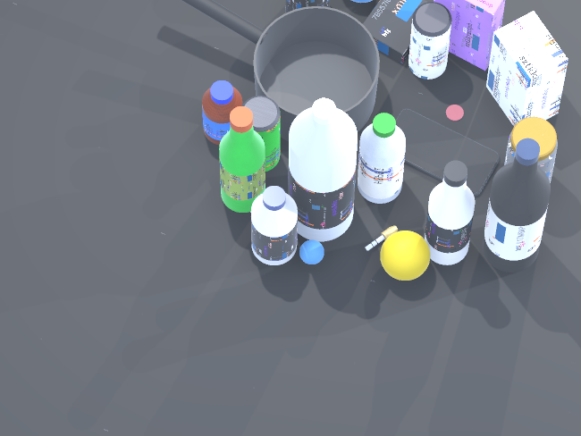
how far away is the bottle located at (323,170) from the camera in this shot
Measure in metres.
About 3.78 meters.
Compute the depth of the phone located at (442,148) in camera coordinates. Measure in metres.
About 4.03 meters.
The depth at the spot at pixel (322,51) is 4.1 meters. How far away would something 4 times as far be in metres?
16.4 meters.
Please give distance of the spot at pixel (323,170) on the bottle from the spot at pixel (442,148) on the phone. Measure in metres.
About 0.3 meters.
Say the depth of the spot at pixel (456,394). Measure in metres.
About 3.89 meters.
